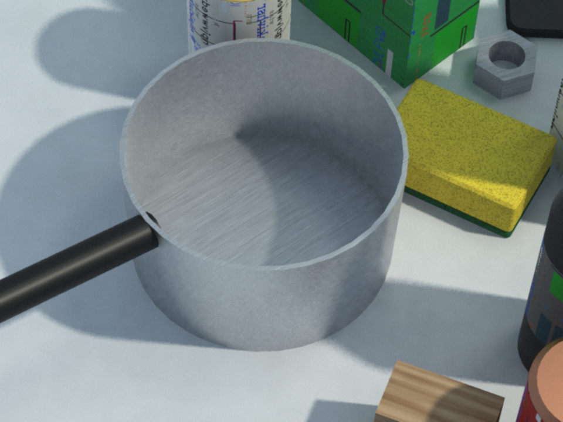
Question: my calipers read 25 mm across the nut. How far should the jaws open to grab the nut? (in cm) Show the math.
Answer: Real size = 2.5 cm (given)
So the width is 2.5 cm.
